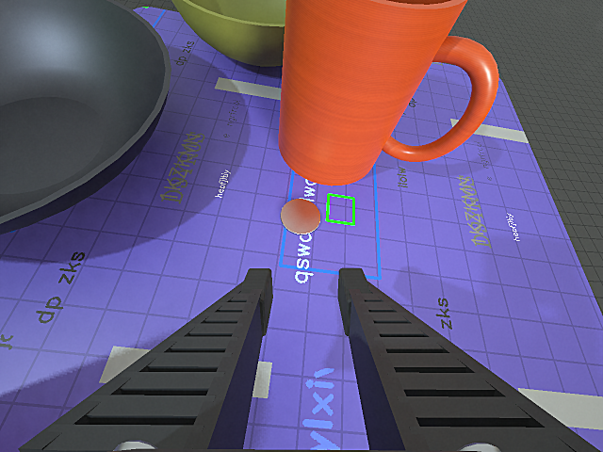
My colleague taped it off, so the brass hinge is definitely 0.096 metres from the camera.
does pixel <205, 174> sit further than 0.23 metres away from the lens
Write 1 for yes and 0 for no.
0

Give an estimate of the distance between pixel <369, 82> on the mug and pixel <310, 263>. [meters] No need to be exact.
0.09 metres.

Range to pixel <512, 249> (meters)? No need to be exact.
0.17 metres.

